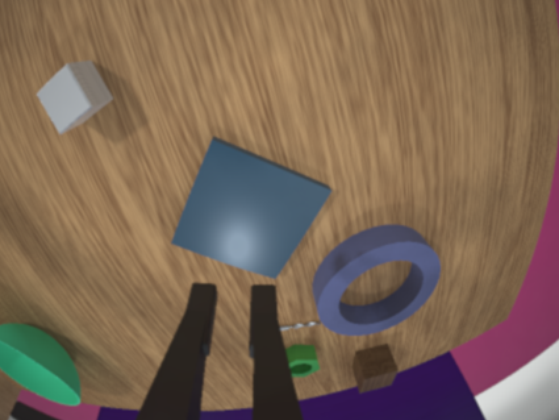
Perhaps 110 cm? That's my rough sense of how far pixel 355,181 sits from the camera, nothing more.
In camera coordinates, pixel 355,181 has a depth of 19.8 cm.
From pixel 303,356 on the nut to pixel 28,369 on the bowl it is 39.3 cm.
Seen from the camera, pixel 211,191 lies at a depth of 18.2 cm.
